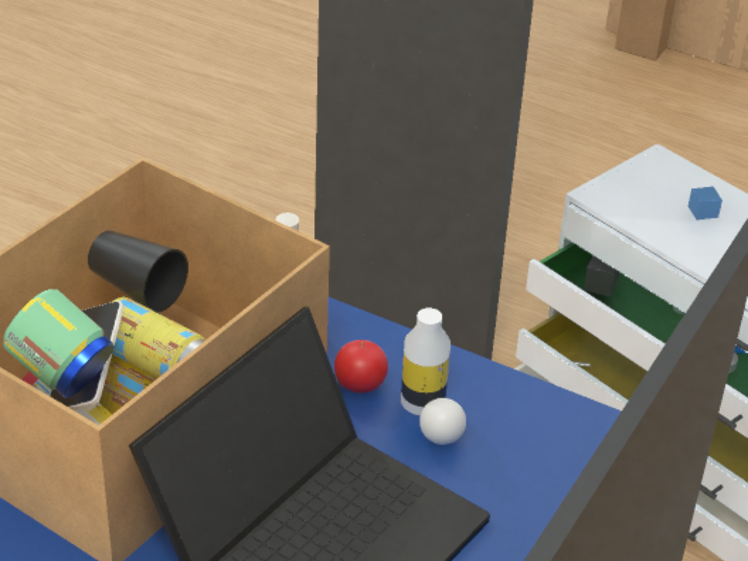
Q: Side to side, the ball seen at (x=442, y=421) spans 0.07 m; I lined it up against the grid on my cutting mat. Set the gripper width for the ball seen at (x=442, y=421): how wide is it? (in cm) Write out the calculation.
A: Real size ~ 7.0 cm (your figure)
There's nothing to calculate: the width is 7.0 cm.
